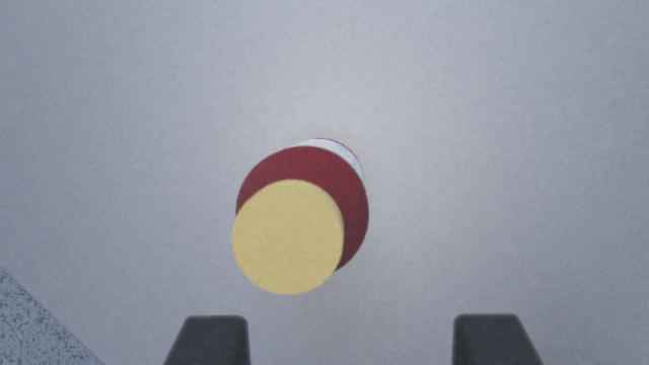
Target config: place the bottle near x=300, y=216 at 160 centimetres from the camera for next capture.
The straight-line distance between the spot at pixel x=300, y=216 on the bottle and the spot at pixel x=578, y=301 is 20 centimetres.
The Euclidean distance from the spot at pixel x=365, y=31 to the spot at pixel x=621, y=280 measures 17.9 centimetres.
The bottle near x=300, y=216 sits 15.1 centimetres from the camera.
